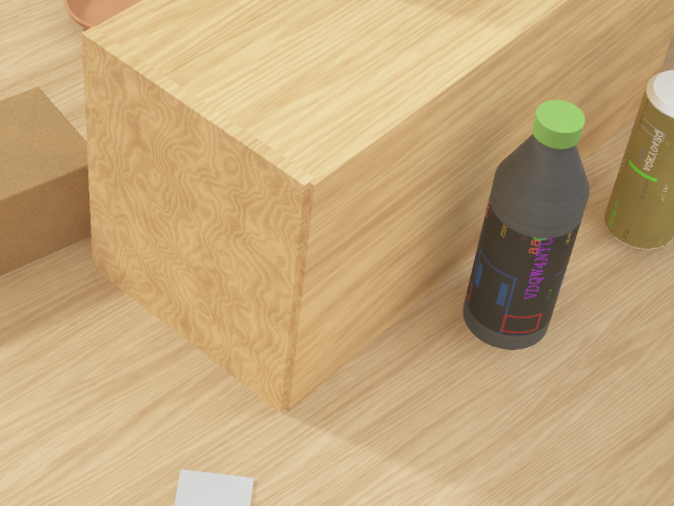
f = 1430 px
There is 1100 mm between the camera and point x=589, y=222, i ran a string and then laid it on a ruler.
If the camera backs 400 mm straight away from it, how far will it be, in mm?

1500 mm.

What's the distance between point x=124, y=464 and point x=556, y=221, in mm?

About 317 mm.

